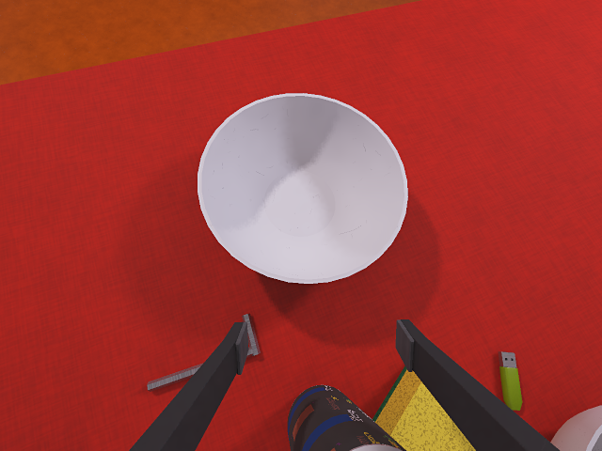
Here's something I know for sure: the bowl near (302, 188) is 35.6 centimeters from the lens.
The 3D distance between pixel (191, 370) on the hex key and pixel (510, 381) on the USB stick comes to 31.9 centimeters.
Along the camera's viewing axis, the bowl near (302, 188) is 35.6 centimeters out.
